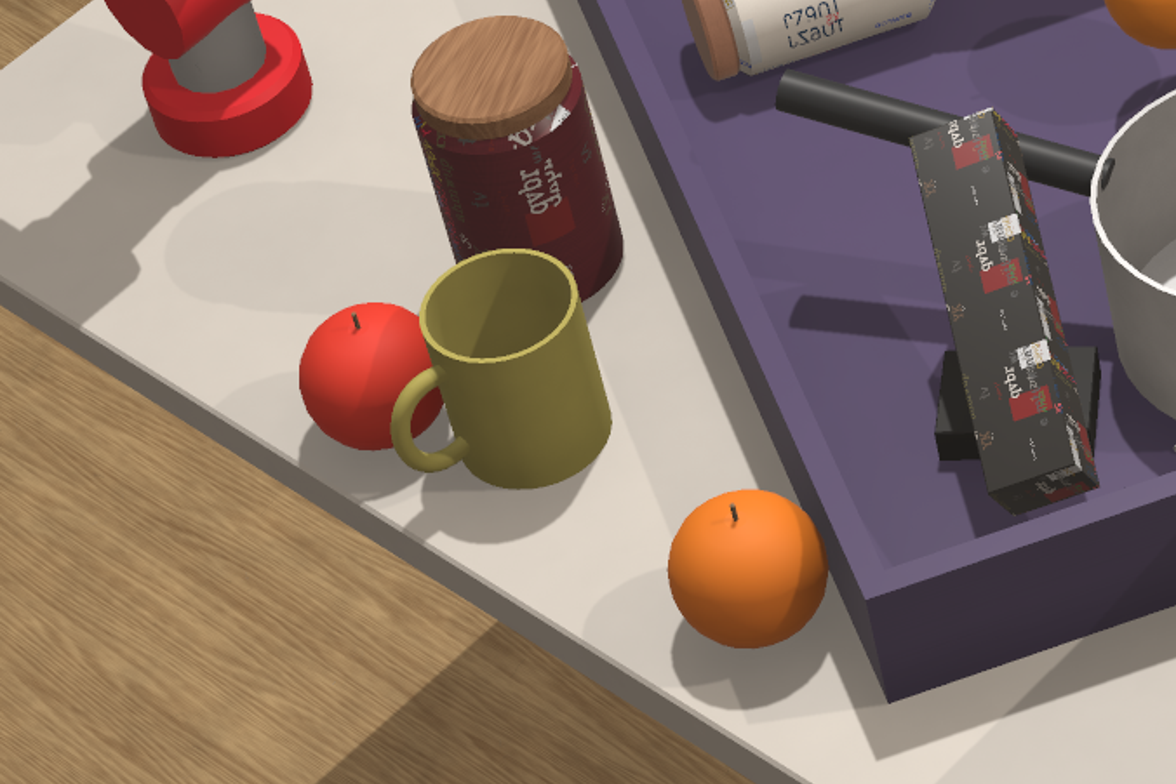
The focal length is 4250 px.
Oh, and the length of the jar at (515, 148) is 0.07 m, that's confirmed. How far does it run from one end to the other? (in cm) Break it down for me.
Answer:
True size ≈ 7.0 cm (as stated)
There's nothing to calculate: the length is 7.0 cm.
